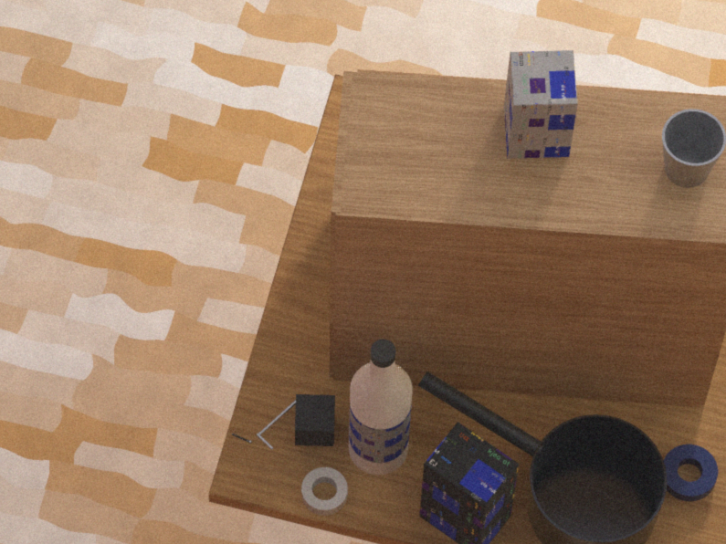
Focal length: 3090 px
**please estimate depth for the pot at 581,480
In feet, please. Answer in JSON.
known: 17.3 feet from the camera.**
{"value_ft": 17.3}

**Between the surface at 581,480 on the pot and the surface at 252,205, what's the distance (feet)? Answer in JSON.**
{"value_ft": 4.7}

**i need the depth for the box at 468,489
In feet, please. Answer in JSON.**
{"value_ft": 16.4}

